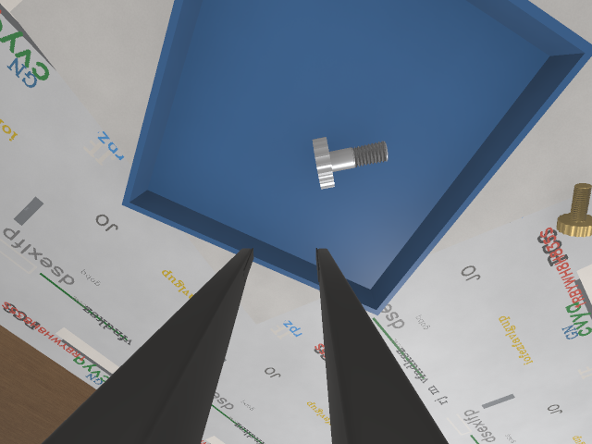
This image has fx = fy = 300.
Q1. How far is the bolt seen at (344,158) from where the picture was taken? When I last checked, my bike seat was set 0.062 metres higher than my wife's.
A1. 0.167 metres

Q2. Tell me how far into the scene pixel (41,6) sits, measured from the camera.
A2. 0.161 metres

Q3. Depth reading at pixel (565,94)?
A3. 0.169 metres

